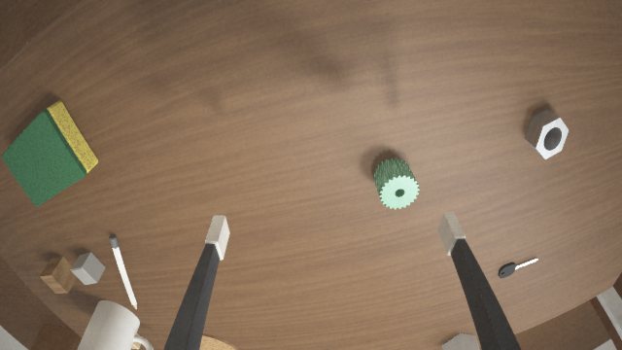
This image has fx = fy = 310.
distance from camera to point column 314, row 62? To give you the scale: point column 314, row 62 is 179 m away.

I think there's been a mix-up: it looks like 179 millimeters, not 179 m.

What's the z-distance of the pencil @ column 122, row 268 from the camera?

About 275 millimeters.

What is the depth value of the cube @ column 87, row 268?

Approximately 258 millimeters.

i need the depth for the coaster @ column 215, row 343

The depth is 359 millimeters.

